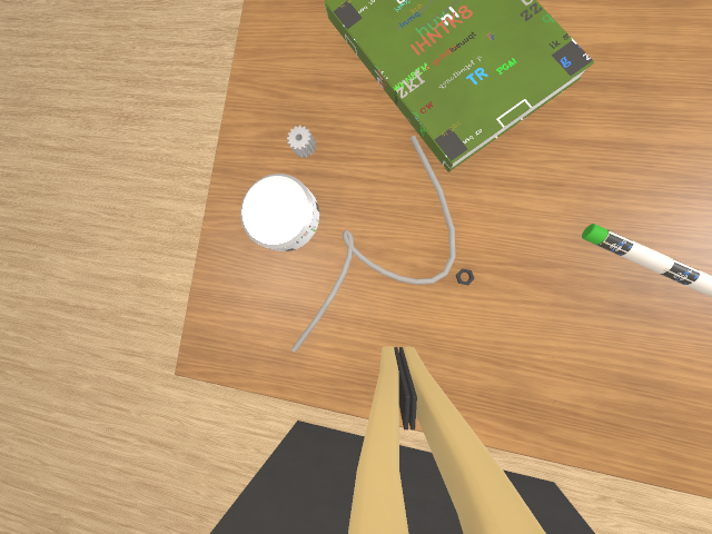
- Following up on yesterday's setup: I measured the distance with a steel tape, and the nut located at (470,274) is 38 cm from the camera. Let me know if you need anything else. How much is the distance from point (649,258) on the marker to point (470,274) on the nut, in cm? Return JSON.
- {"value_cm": 19.9}
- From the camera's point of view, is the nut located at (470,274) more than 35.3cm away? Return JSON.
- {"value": true}
